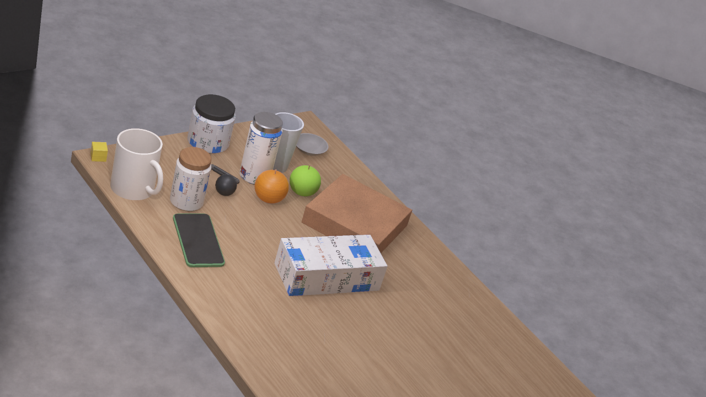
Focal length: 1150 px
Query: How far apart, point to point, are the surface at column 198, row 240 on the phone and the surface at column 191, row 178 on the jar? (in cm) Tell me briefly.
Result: ~12 cm
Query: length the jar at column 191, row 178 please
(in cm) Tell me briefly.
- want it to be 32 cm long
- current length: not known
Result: Approximately 12 cm.
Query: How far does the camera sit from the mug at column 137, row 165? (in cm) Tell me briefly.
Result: 213 cm.
